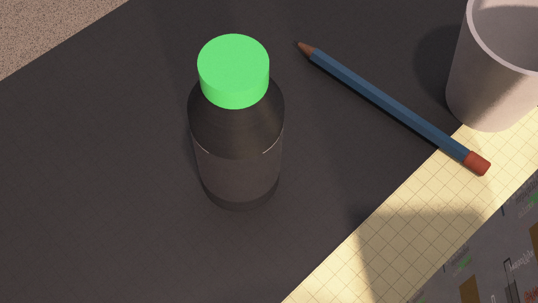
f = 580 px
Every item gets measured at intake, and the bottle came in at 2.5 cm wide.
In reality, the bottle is 2.5 cm wide.
